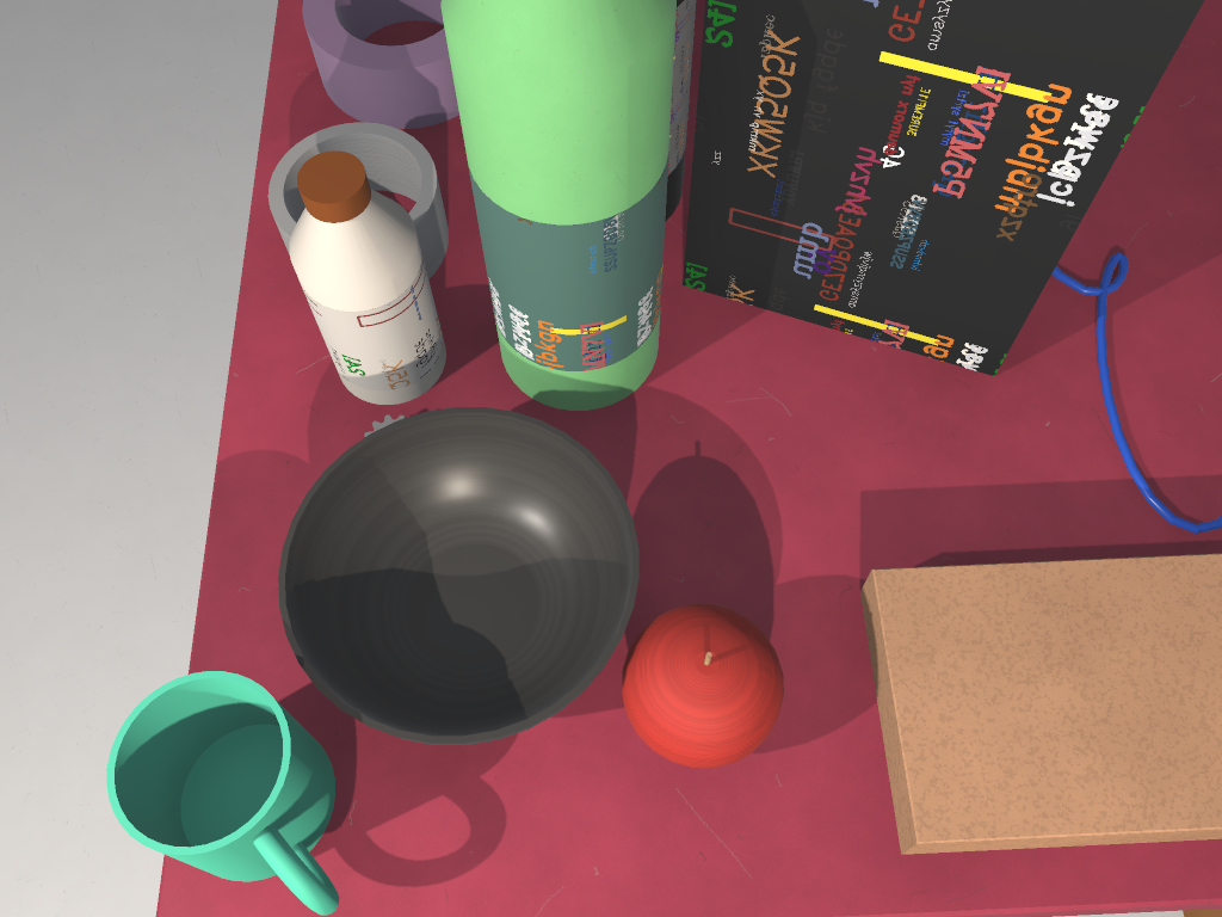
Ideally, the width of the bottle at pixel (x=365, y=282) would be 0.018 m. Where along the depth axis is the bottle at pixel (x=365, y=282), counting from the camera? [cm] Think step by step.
Actual size ≈ 5.8 cm
Edge pixels: (308, 299), (422, 254)
Size in pixels = sqrt((422 - 308)^2 + (299 - 254)^2) = 123 px
Focal length ≈ 1120 px
Depth = focal length * actual size / size in pixels = 1120 * 5.8 / 123 = 52.8 cm
